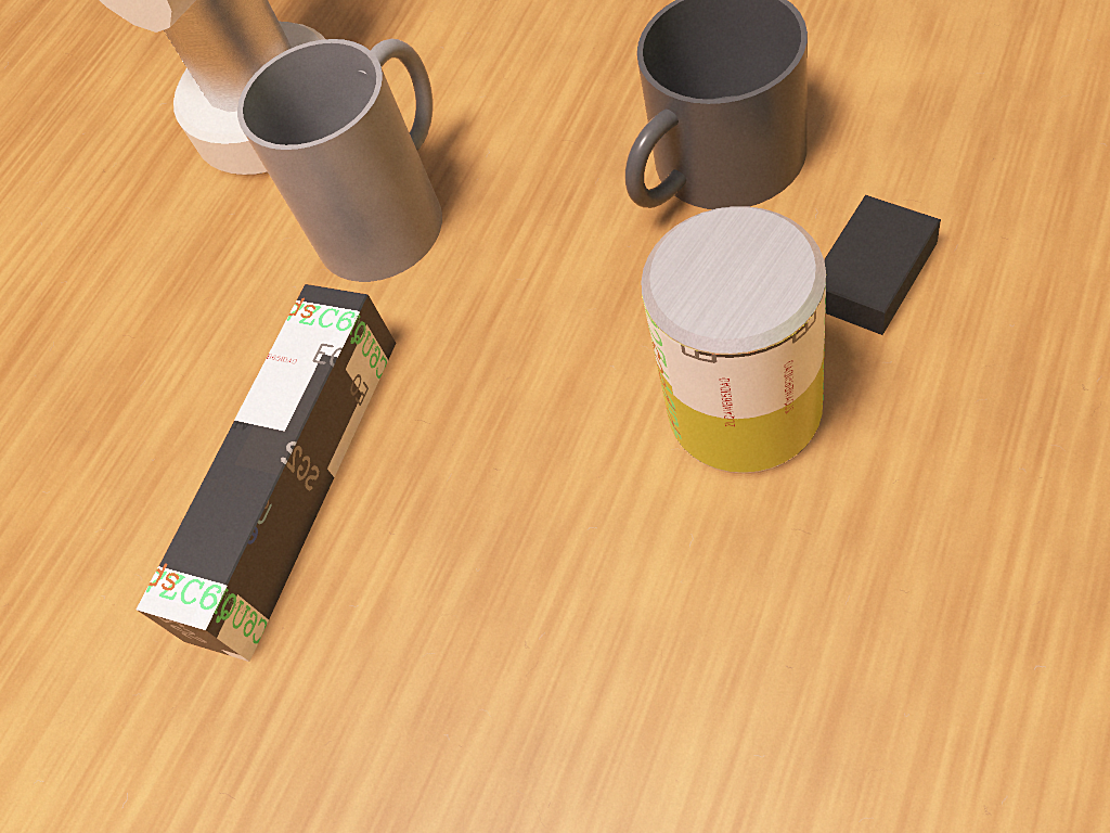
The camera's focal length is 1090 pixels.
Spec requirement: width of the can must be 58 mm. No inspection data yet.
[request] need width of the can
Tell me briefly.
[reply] Looks like 71 mm.
